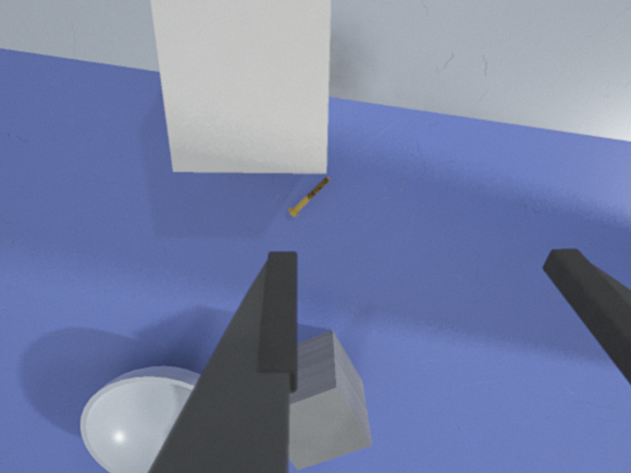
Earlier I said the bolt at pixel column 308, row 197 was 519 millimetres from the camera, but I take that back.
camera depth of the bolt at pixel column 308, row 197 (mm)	179
